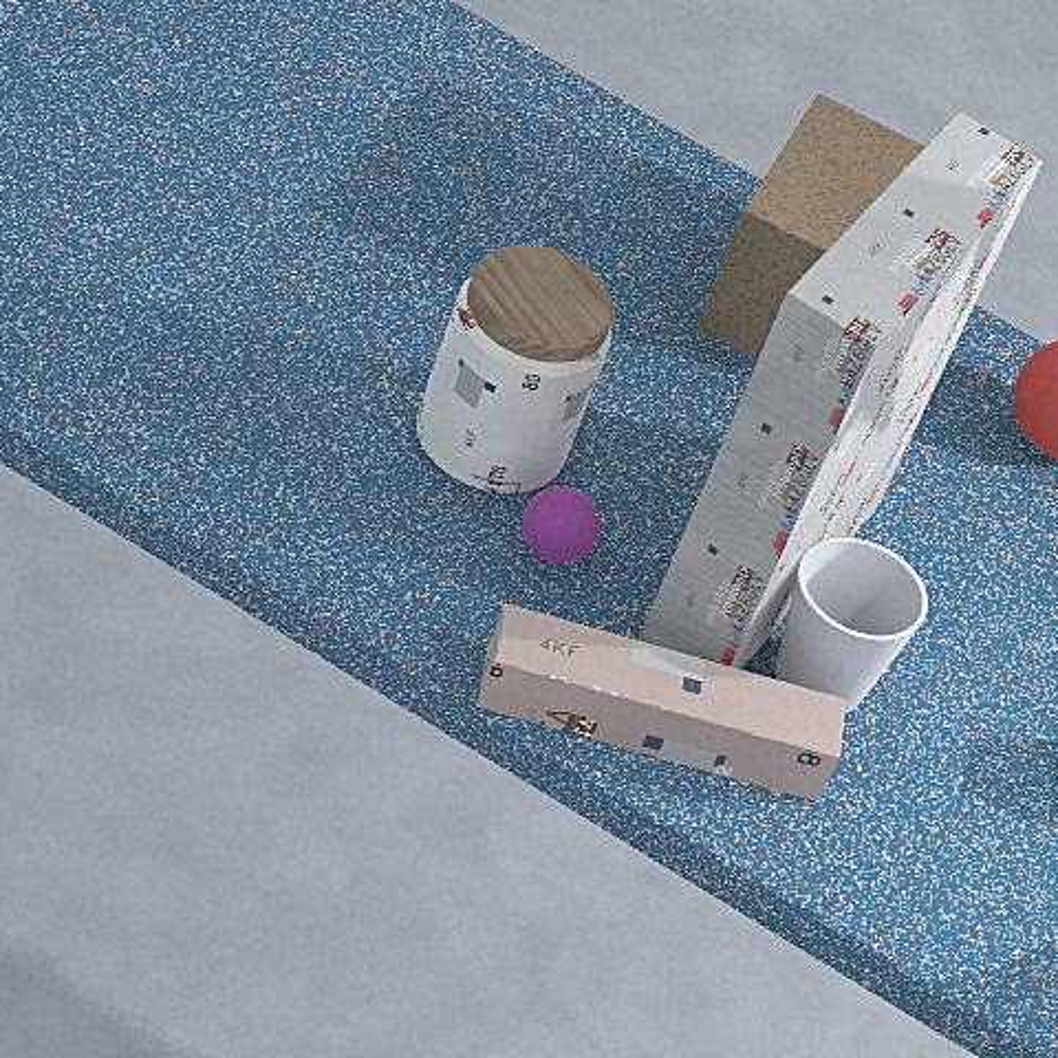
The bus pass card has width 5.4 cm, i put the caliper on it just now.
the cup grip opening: 6 cm
